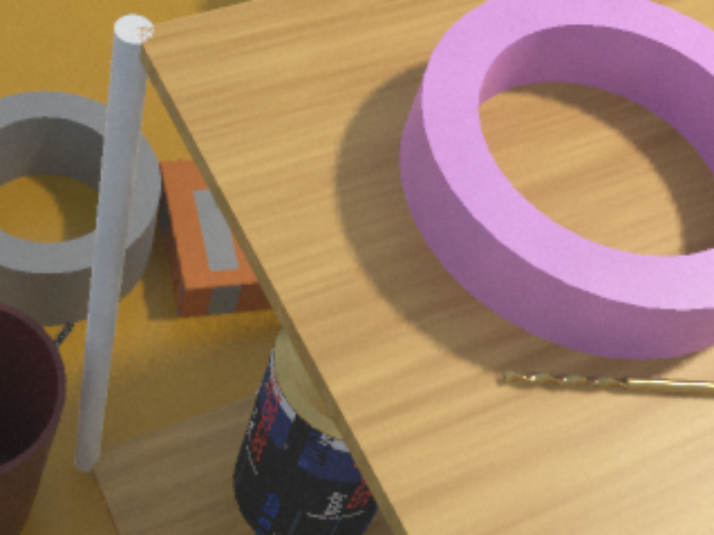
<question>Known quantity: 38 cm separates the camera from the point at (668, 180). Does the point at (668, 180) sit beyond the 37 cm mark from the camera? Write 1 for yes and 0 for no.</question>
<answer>1</answer>
